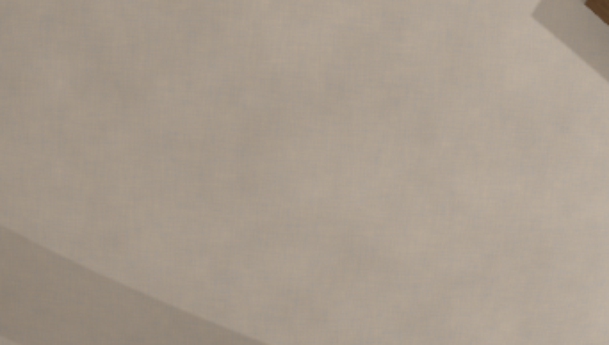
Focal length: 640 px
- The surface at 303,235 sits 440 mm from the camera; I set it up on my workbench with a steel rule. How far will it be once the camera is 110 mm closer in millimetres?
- 330 mm.
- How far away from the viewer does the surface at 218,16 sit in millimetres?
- 403 mm.
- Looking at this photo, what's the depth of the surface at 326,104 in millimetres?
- 420 mm.
